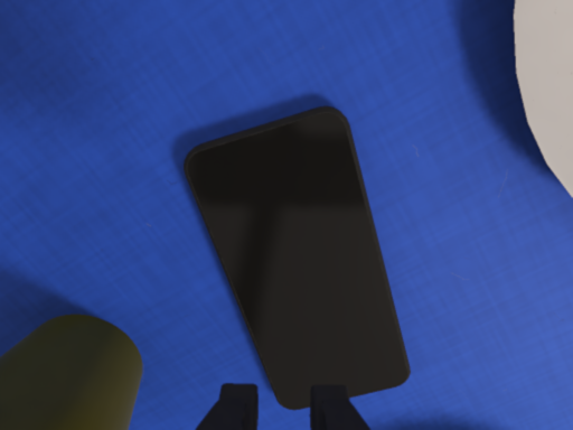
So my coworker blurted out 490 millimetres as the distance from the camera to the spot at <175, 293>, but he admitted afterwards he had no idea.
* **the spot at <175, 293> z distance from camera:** 199 millimetres
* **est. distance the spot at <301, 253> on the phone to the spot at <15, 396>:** 117 millimetres
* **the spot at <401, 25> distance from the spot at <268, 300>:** 127 millimetres
